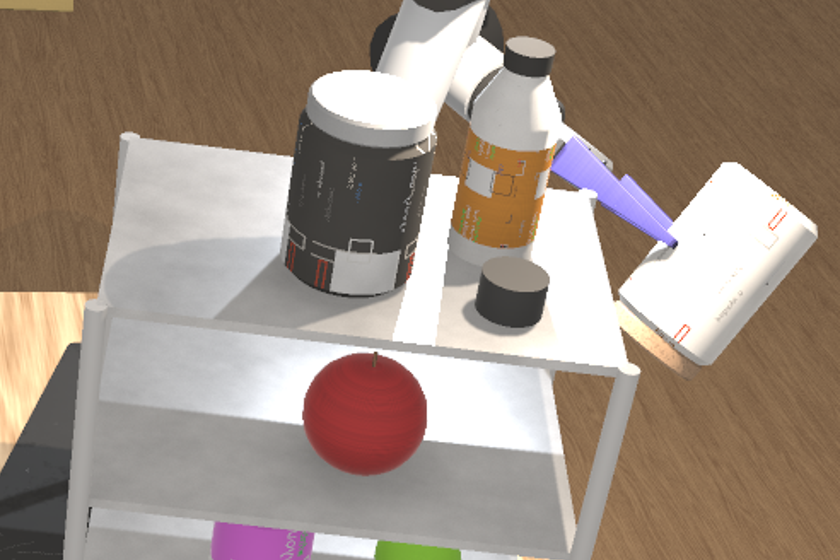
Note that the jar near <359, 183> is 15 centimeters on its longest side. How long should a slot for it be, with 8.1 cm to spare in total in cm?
Going by the figure you gave, it's 23.1 cm.
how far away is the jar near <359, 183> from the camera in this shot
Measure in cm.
124.3 cm from the camera.
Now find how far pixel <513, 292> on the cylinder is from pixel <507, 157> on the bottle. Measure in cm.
I get 9.7 cm.
